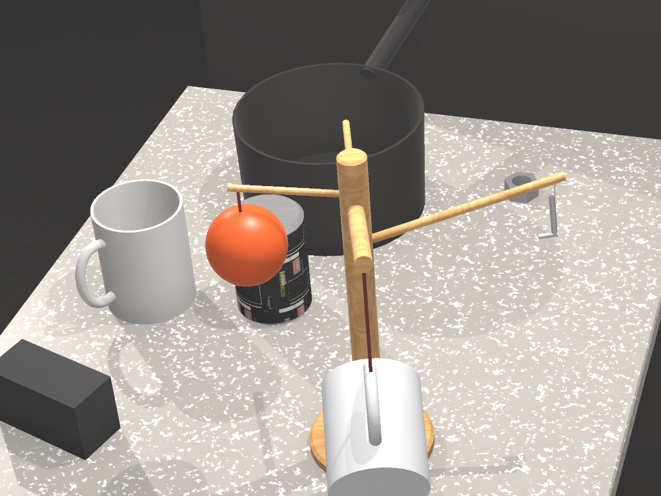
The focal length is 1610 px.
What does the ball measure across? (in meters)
Roughly 0.07 m
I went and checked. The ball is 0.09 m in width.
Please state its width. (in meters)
0.09 m
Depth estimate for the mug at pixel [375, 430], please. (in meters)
Roughly 1.7 m
